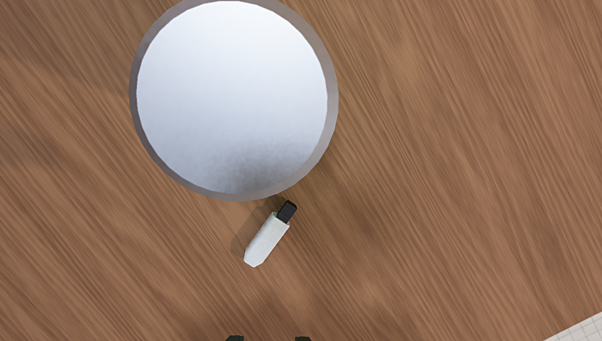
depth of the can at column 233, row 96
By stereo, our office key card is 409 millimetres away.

119 millimetres

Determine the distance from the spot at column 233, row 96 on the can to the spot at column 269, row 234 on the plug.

145 millimetres

